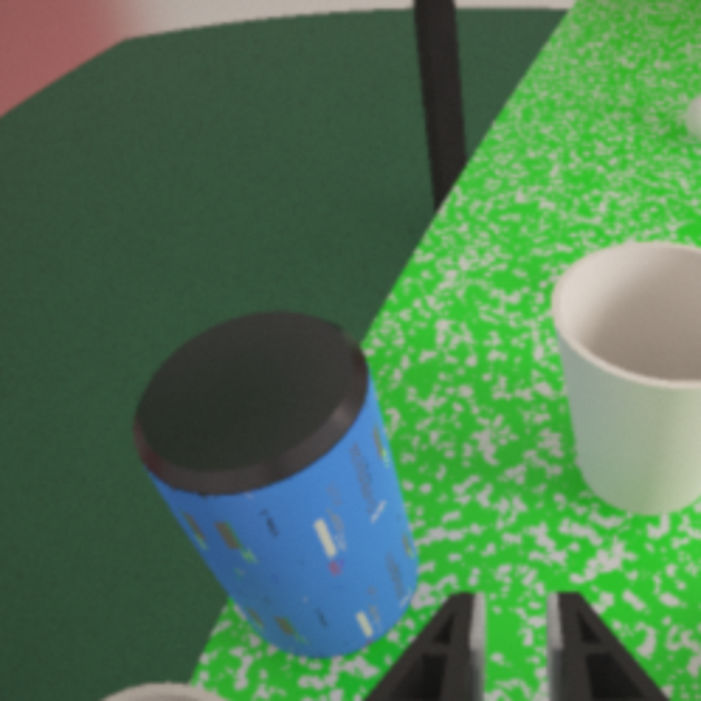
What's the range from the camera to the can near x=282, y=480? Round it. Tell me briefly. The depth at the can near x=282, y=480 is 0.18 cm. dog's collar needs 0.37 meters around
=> That 0.18 cm doesn't fit this picture. I'd estimate 0.18 meters.
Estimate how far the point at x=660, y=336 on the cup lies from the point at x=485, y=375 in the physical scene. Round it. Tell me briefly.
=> Looks like 0.09 meters.
